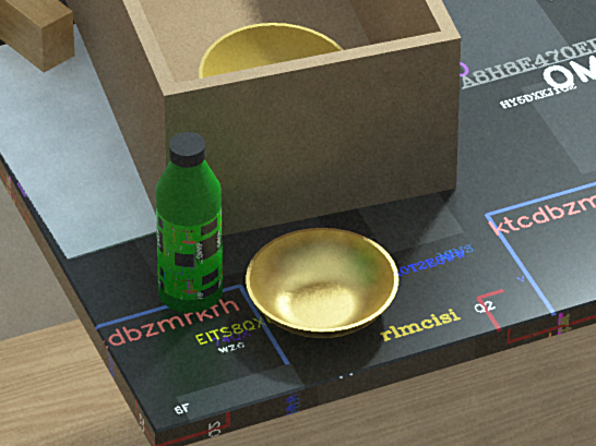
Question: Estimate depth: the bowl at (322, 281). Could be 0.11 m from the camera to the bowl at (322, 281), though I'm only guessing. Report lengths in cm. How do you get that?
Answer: Actual size ≈ 12.7 cm
Endpoints: (247, 282), (397, 282)
Size in the image = 397 − 247 = 150 px
Focal length ≈ 4410 px
Depth = focal length × actual size ÷ size in the image = 4410 × 12.7 ÷ 150 = 373.4 cm
